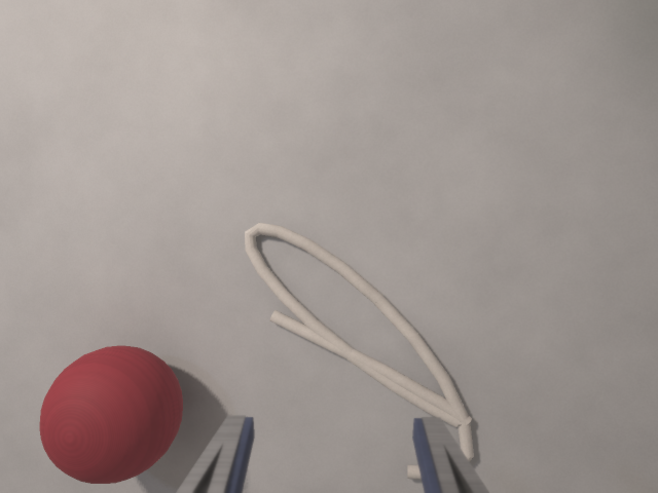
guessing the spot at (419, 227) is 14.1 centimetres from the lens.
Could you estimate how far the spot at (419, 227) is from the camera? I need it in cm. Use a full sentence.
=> The camera is separated from the spot at (419, 227) by 21.2 centimetres.
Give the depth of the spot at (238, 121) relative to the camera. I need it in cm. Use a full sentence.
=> The distance between the lens and the spot at (238, 121) is 22.5 centimetres.
